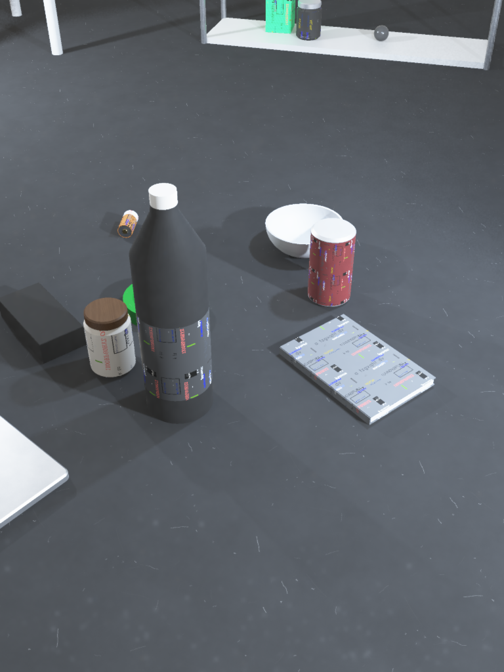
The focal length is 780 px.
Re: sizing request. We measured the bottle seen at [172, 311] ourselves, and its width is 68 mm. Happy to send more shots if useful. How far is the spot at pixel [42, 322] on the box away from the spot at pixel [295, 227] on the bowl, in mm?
381
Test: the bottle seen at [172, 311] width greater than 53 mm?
yes
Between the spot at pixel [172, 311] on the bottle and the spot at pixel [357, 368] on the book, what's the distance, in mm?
242
